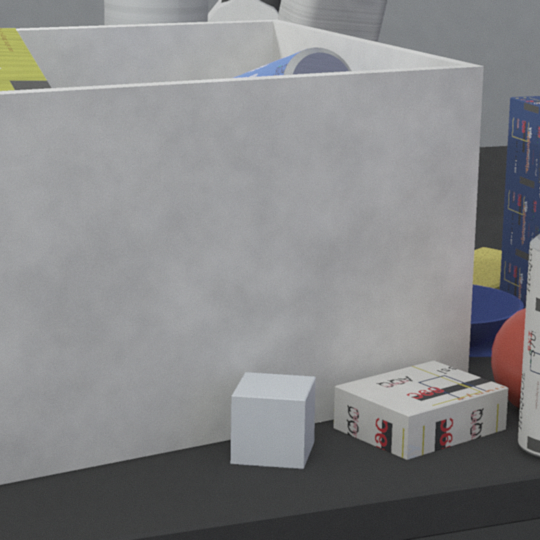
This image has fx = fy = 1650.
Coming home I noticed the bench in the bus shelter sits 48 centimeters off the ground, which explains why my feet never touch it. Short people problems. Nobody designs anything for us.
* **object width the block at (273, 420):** 4.9 centimeters
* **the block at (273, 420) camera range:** 96.1 centimeters
